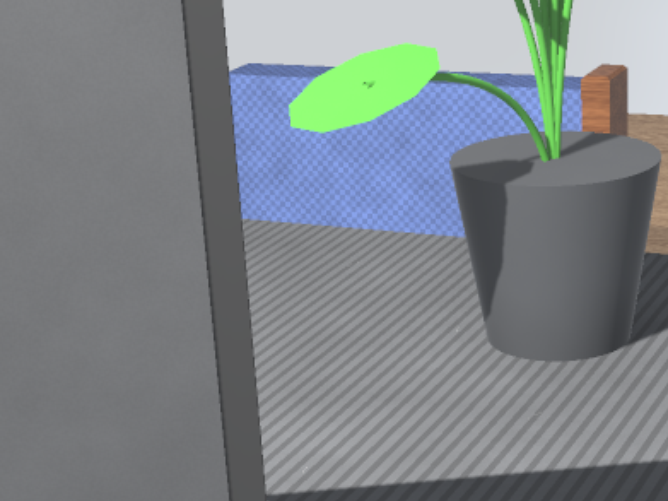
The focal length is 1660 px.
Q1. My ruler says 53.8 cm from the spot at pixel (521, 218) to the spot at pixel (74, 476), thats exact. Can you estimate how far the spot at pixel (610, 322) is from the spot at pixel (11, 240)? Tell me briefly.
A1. Straight line: 62.1 cm.

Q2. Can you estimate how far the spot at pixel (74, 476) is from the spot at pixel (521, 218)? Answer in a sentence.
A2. I get 53.8 cm.

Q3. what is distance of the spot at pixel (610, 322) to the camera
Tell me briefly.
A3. Depth: 106.9 cm.

